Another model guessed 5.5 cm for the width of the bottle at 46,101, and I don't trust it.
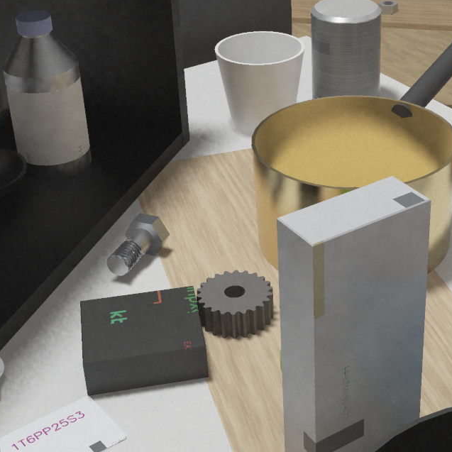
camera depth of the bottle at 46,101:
89.8 cm.
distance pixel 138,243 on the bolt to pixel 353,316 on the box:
30.1 cm.
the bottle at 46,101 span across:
6.4 cm.
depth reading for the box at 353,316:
58.1 cm.
